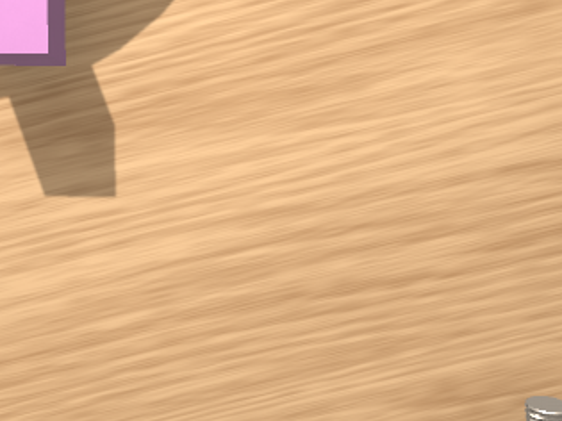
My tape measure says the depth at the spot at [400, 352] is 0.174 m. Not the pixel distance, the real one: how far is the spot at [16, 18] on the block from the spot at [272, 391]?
Straight line: 0.126 m.
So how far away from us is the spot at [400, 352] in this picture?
The depth is 0.174 m.
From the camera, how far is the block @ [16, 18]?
The depth is 0.128 m.
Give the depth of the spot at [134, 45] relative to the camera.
0.152 m.
